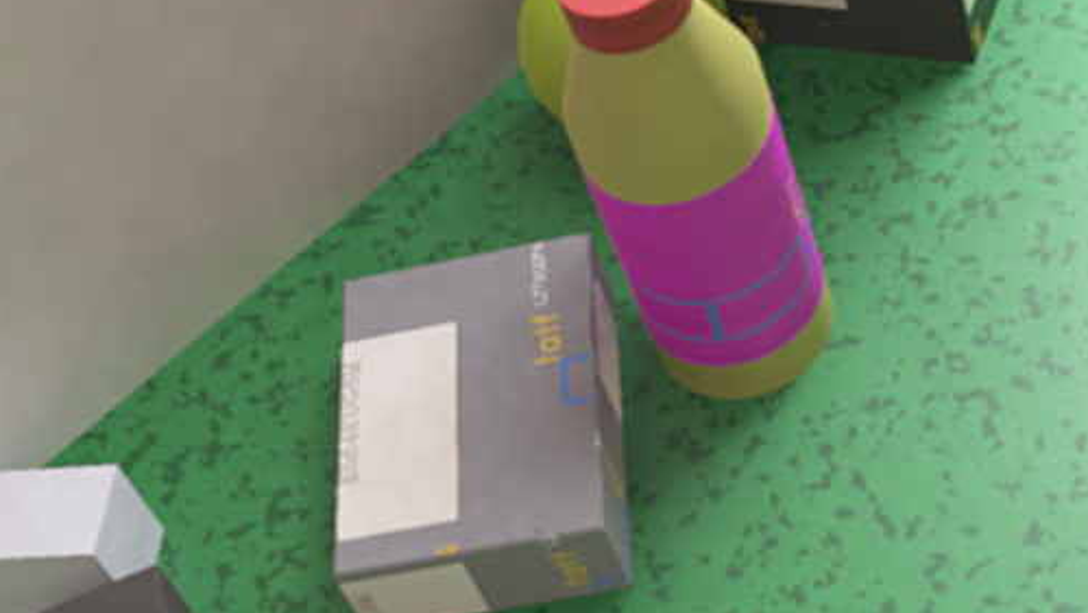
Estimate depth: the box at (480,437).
60.5 centimeters
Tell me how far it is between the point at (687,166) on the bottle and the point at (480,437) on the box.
9.7 centimeters
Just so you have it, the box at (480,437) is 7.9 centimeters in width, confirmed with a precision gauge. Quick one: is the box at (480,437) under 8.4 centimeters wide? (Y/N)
Y
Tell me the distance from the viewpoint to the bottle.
61.2 centimeters
